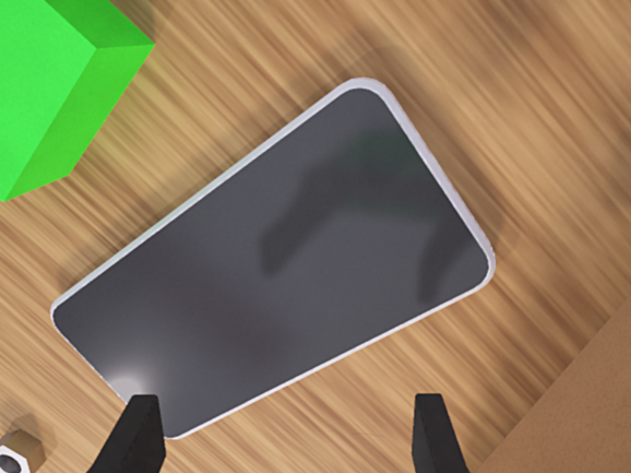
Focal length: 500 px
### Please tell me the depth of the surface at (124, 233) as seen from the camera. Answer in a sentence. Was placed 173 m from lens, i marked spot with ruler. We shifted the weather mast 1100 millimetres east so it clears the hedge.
173 m can't be right. It looks like about 173 millimetres.

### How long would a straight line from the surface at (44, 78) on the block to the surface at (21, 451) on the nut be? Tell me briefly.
Just about 171 millimetres.

